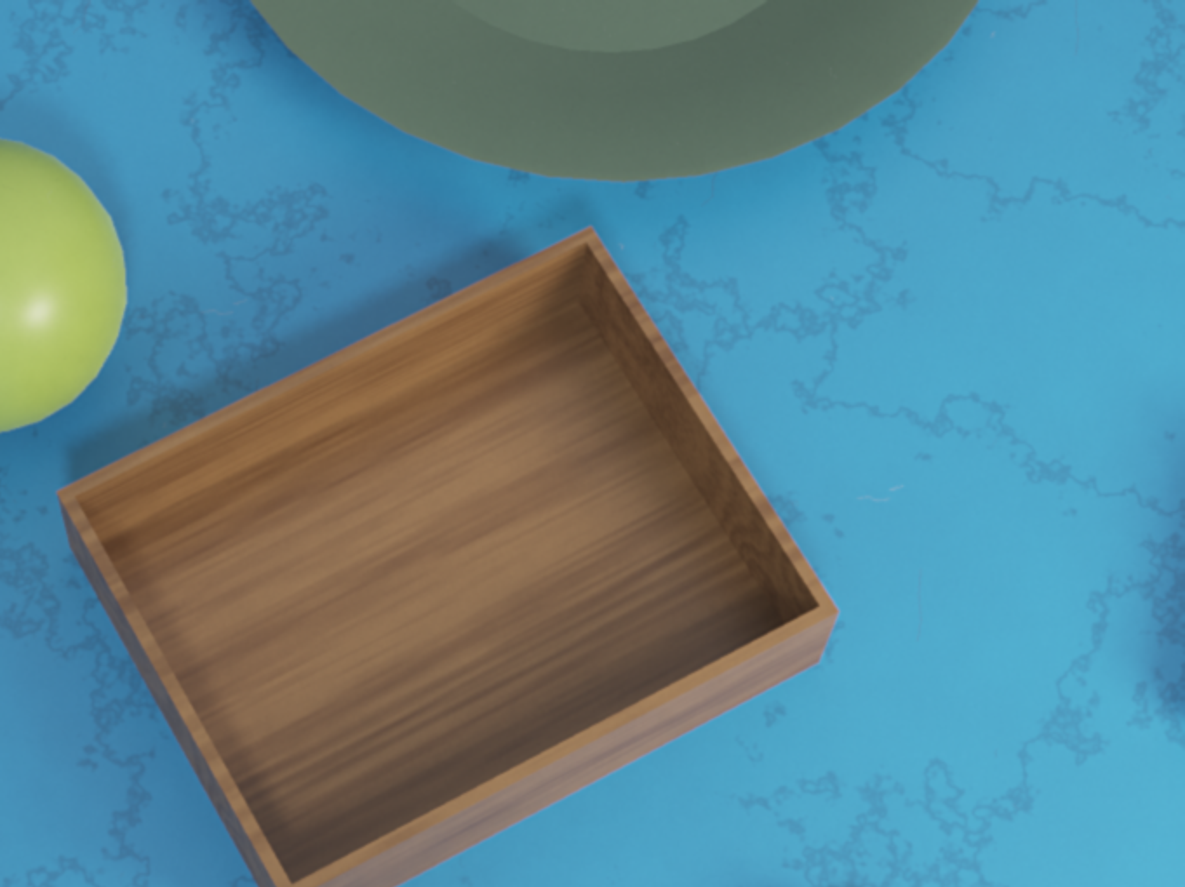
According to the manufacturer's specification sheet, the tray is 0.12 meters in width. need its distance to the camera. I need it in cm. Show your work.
Actual span = 12.0 cm (from the question)
Edge pixels: (166, 720), (719, 427)
Span in the image = √((719 − 166)² + (720 − 427)²) = 626 px
Focal length ≈ 3100 px
Distance = focal length × actual span ÷ span in the image = 3100 × 12.0 ÷ 626 = 59.4 cm
